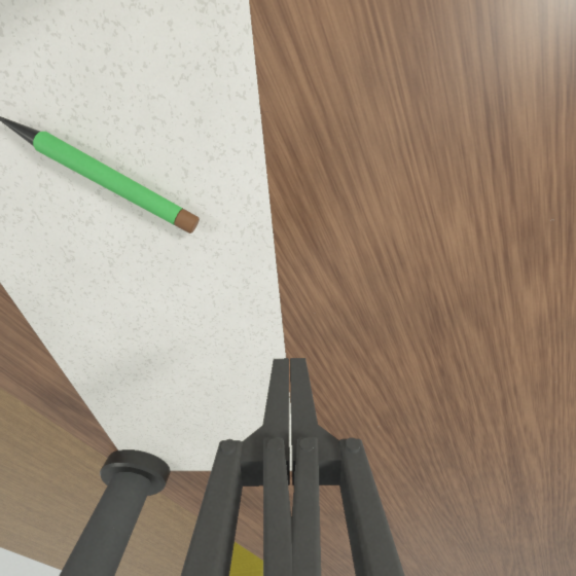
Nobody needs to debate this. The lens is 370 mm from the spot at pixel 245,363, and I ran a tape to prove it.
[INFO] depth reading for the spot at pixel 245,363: 370 mm
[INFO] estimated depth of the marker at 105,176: 234 mm
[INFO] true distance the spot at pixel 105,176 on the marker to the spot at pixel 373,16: 247 mm
